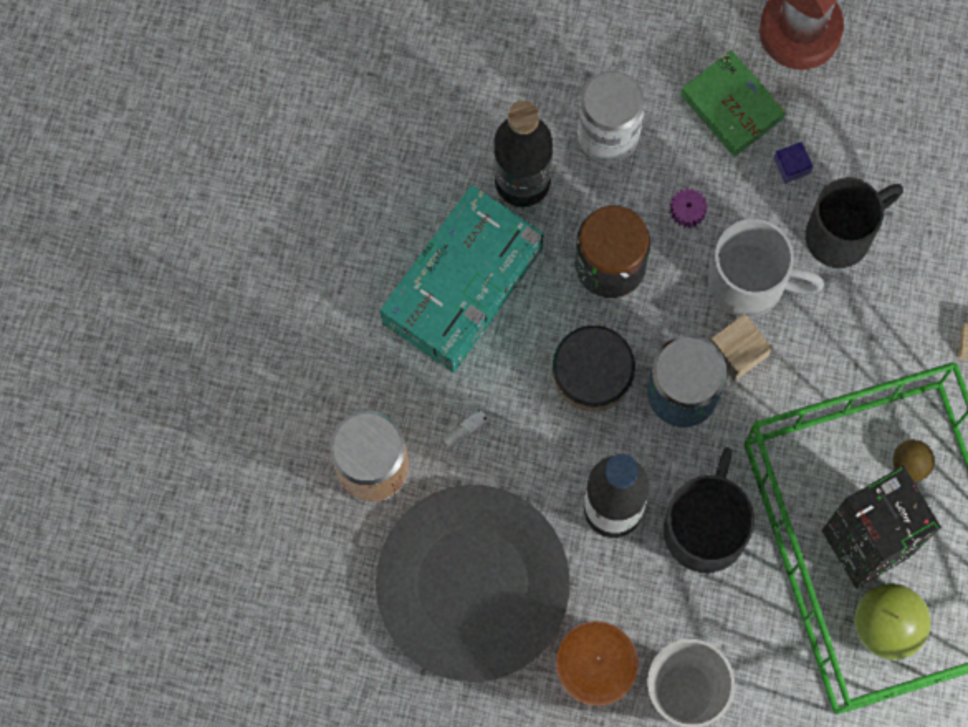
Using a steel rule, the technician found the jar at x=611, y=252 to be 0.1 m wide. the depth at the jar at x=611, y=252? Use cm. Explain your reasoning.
Physical span = 10.0 cm (given)
Edges: (576, 251), (649, 251)
Apparent span = 649 - 576 = 73 px
Focal length ≈ 2560 px
Distance = focal length * physical span / apparent span = 2560 * 10.0 / 73 = 350.7 cm
